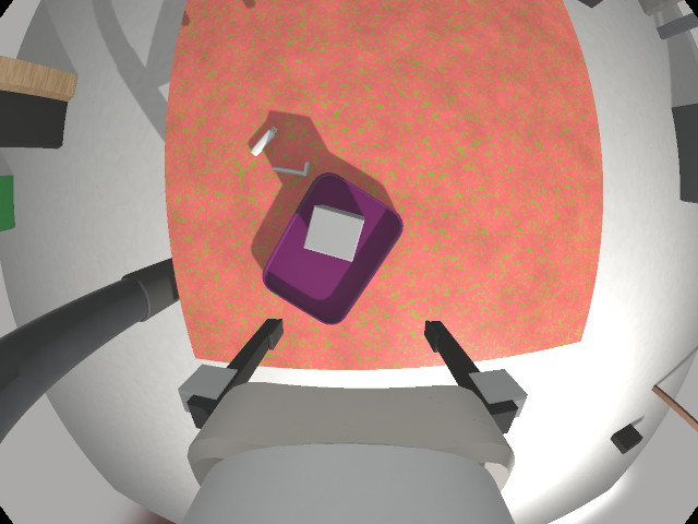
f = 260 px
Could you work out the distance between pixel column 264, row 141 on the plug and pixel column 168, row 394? 1636 mm.
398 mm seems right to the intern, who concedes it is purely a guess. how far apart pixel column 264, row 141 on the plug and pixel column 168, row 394 1636 mm.
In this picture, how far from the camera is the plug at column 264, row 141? 303 mm.
